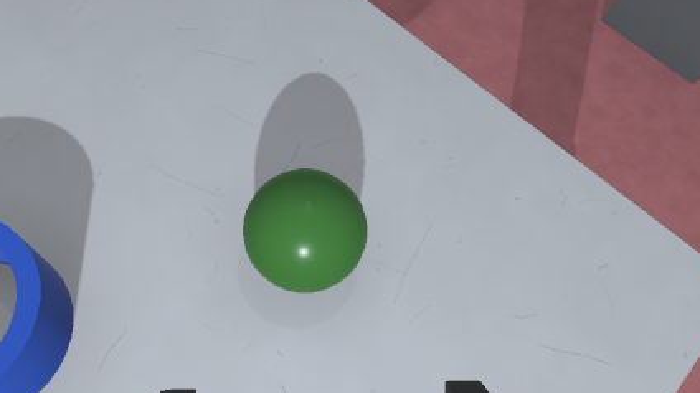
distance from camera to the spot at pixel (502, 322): 32.9 centimetres
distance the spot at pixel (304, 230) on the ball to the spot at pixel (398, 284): 8.5 centimetres
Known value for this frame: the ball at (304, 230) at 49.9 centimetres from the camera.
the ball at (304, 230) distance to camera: 49.9 centimetres
